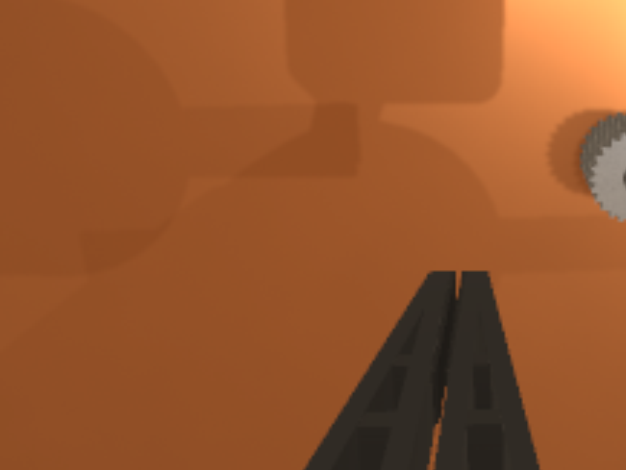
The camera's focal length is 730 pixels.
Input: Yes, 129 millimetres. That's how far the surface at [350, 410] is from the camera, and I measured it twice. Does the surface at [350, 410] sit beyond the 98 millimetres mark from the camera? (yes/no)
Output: Yes.
